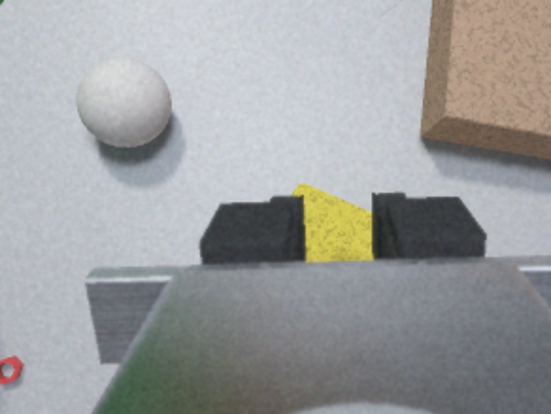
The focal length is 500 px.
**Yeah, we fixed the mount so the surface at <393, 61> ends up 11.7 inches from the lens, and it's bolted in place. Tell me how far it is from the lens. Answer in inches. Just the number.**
11.7

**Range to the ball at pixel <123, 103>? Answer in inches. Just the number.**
9.5

